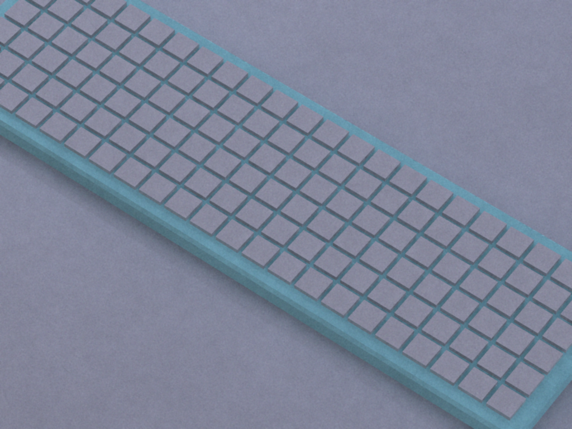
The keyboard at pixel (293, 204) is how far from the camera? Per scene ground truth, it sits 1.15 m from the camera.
1.15 m.
